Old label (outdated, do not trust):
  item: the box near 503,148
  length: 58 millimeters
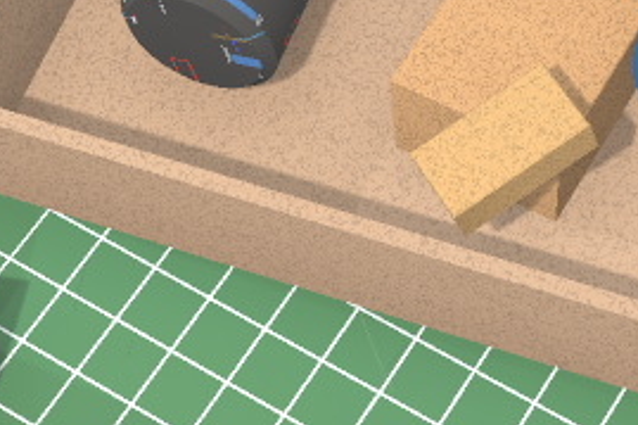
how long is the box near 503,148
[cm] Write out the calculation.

Distance ≈ 76.9 cm
Edges: (437, 195), (572, 102)
Size in the image = √((572 - 437)² + (195 - 102)²) = 164 px
Focal length ≈ 1710 px
Actual size = distance · size in the image / focal length = 76.9 · 164 / 1710 = 7.4 cm
